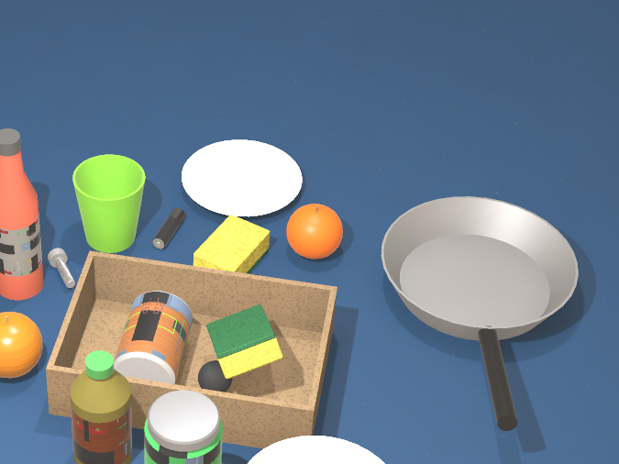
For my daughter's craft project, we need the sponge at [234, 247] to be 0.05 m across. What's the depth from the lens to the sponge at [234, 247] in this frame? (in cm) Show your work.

Actual size ≈ 7.9 cm
Opposite edges: (207, 239), (267, 248)
Apparent size = sqrt((267 - 207)^2 + (248 - 239)^2) = 61 px
Focal length ≈ 1540 px
Distance from the camera = focal length * actual size / apparent size = 1540 * 7.9 / 61 = 199.4 cm
